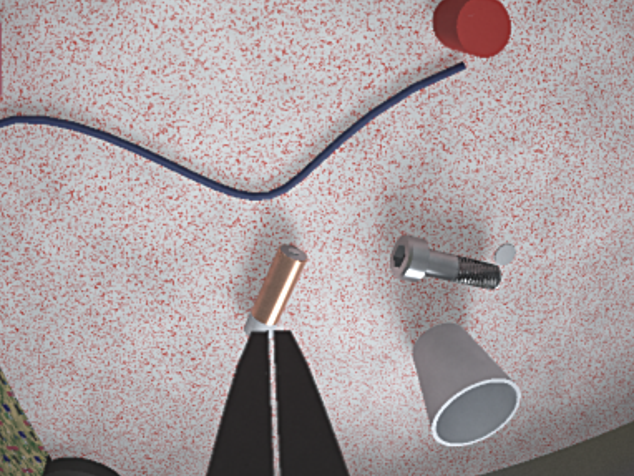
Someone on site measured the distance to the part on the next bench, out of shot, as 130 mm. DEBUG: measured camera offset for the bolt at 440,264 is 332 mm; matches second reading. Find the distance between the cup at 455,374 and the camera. About 332 mm.
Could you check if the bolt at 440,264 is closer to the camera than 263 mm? No.
